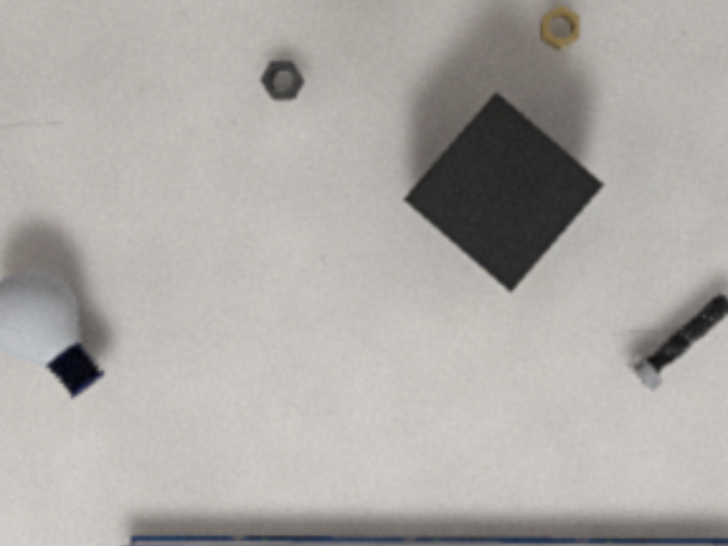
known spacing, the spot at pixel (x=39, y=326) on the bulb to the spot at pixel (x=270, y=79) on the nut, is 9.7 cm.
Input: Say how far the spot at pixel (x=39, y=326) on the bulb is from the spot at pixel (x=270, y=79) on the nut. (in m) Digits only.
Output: 0.097
